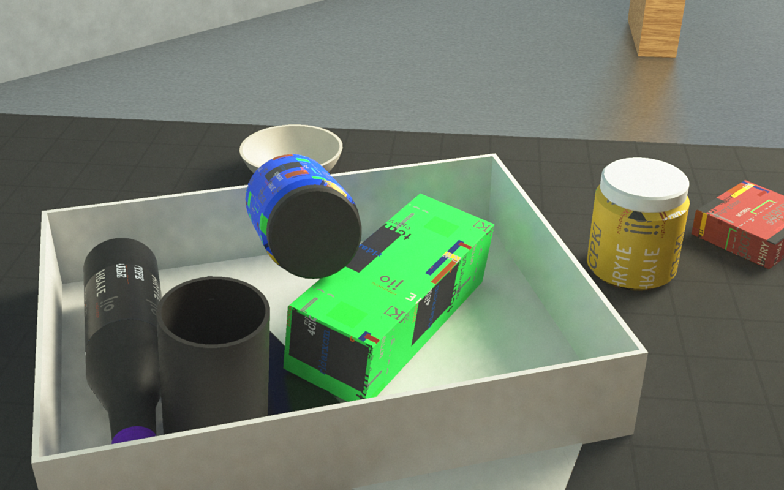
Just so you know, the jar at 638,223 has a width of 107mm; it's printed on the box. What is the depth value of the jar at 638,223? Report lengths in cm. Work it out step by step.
Physical span = 10.7 cm (given)
Opposite edges: (592, 217), (684, 230)
Span in pixels = √((684 - 592)² + (230 - 217)²) = 93 px
Focal length ≈ 1010 px
Distance from the camera = focal length × physical span / span in pixels = 1010 × 10.7 / 93 = 116.2 cm
